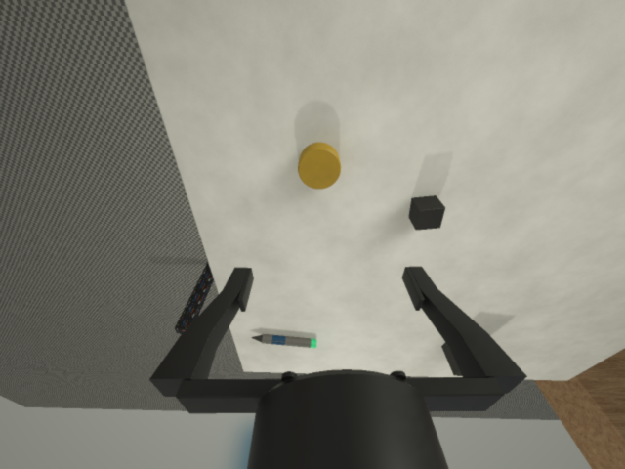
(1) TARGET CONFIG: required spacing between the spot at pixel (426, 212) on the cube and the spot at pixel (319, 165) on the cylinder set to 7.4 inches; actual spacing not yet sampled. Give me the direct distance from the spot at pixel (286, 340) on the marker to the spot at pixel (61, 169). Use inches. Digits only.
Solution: 63.7
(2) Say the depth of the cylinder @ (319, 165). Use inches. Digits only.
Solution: 10
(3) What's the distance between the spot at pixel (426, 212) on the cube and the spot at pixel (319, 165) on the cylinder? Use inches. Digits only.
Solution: 5.4
